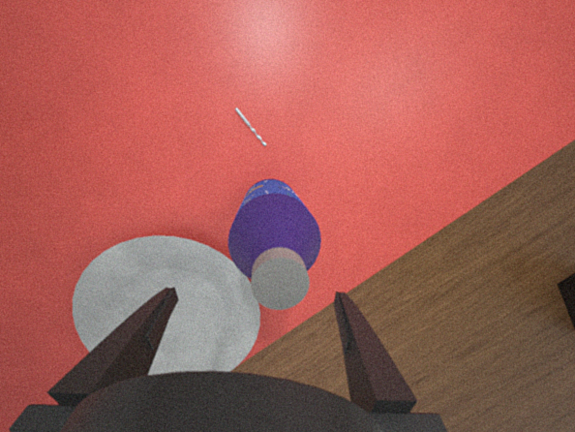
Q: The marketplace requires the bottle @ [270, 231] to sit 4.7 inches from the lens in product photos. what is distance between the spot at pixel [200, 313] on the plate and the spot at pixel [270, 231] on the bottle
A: 9.8 inches.
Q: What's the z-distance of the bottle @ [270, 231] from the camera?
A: 5.6 inches.
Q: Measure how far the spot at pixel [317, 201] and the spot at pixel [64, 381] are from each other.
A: 10.6 inches.
